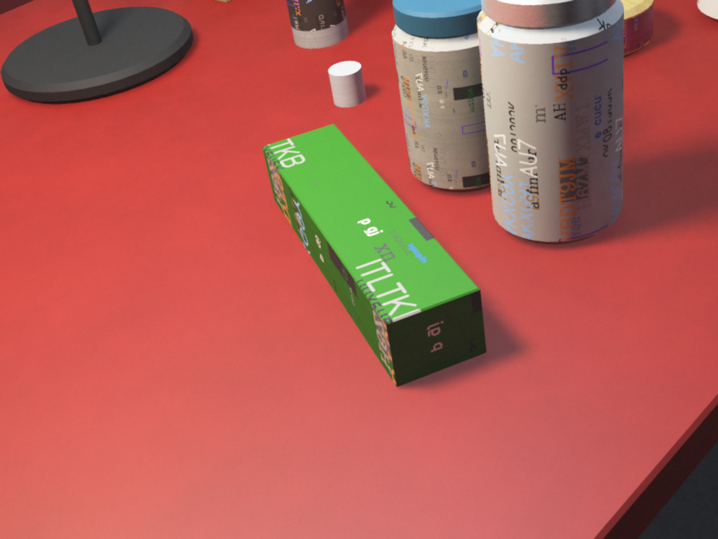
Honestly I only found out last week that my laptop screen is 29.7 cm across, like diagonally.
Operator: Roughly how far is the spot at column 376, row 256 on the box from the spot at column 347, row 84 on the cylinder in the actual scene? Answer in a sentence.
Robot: The 3D distance between the spot at column 376, row 256 on the box and the spot at column 347, row 84 on the cylinder comes to 24.7 cm.
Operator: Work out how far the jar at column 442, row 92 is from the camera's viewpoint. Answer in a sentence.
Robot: The jar at column 442, row 92 has a depth from the camera of 54.4 cm.
